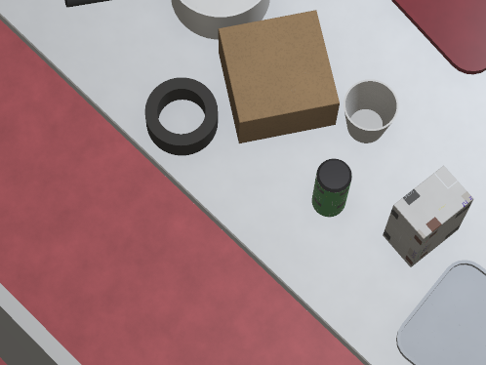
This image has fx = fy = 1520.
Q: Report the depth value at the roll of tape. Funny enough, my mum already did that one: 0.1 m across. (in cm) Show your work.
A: Actual size ≈ 10.0 cm (your figure)
Edges: (145, 116), (217, 116)
Apparent size = 217 − 145 = 72 px
Distance from the camera = focal length × actual size / apparent size = 1520 × 10.0 / 72 = 211.1 cm
